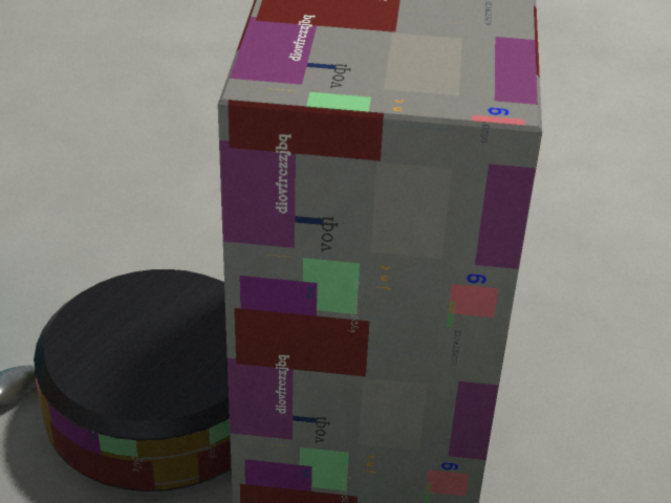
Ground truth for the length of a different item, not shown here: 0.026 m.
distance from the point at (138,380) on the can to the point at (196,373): 0.02 m
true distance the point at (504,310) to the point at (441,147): 0.044 m
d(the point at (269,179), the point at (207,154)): 0.333 m
